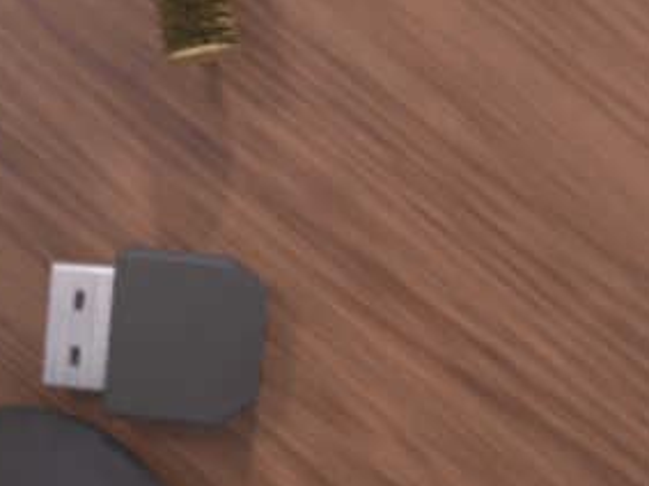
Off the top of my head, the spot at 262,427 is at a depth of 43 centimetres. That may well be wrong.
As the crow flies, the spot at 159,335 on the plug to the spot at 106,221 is 2 centimetres.
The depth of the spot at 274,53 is 17 centimetres.
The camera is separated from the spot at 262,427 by 17 centimetres.
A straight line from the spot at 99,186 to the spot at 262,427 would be 5 centimetres long.
